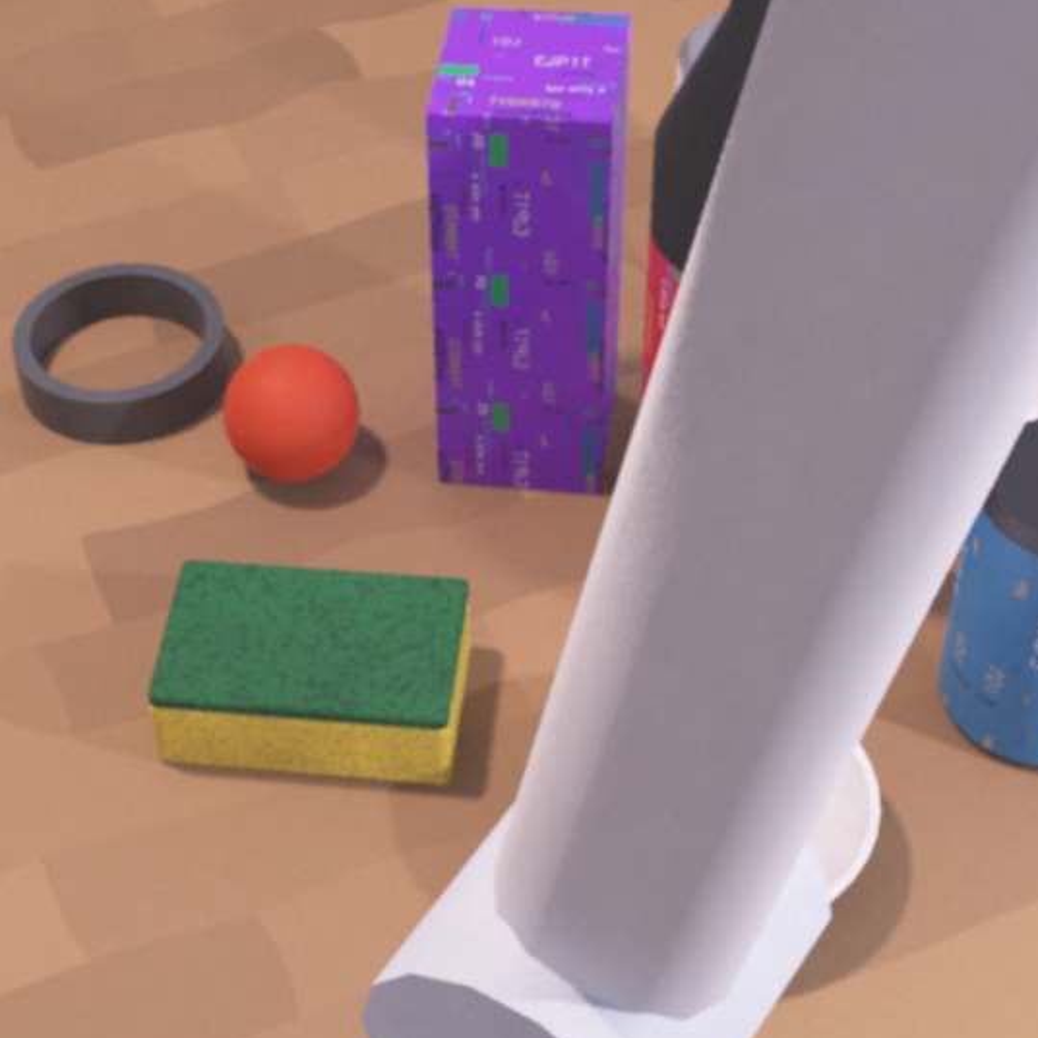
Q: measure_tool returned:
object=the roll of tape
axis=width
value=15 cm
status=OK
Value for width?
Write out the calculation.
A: Physical size ≈ 15.0 cm, as given
Answer: 15.0 cm
